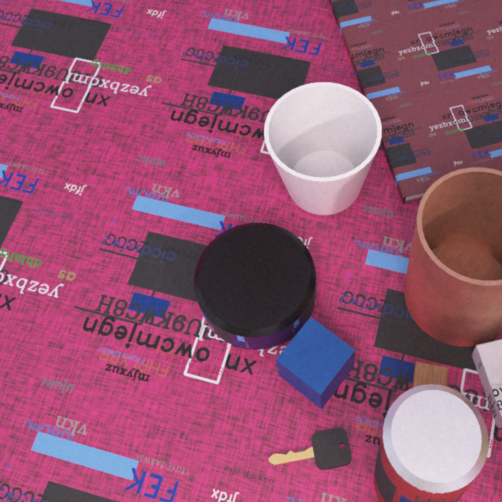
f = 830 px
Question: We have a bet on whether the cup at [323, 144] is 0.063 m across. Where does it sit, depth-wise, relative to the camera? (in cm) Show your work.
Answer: Actual span ≈ 8.1 cm
Edges: (265, 122), (369, 166)
Apparent span = √((369 − 265)² + (166 − 122)²) = 113 px
Distance from the camera = focal length × actual span / apparent span = 830 × 8.1 / 113 = 59.5 cm
